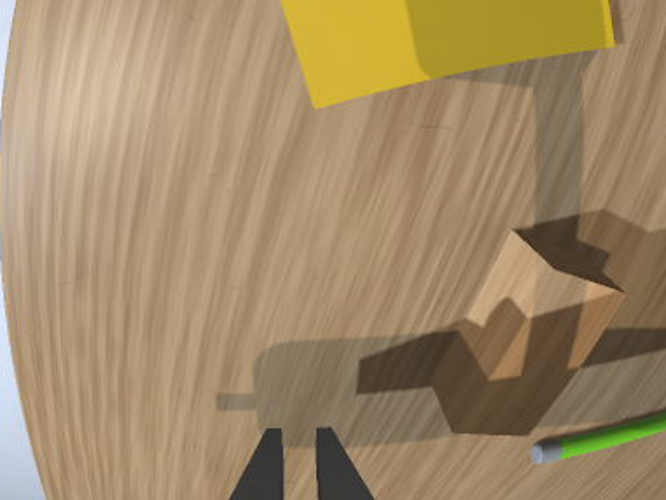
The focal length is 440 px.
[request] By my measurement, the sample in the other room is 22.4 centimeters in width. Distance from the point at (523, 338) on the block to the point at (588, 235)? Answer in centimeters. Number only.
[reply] 4.8
